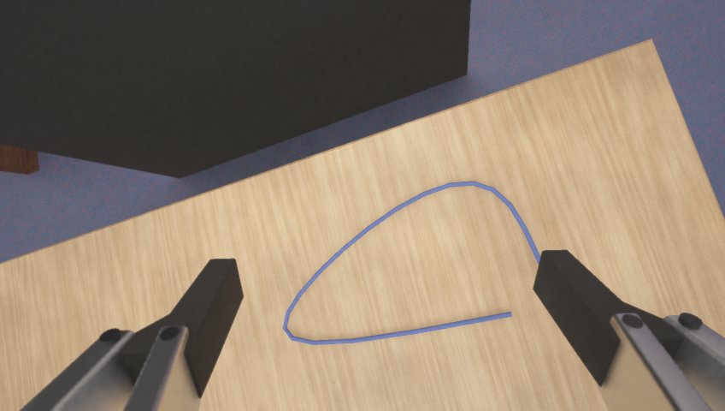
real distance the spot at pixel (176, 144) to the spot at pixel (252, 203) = 883 mm
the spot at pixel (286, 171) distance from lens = 274 mm
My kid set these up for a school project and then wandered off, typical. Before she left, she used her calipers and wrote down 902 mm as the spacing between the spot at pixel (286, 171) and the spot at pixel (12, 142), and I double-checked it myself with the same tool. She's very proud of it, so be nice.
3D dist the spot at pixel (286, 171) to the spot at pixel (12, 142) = 902 mm
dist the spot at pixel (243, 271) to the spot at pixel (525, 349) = 204 mm
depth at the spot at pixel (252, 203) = 280 mm
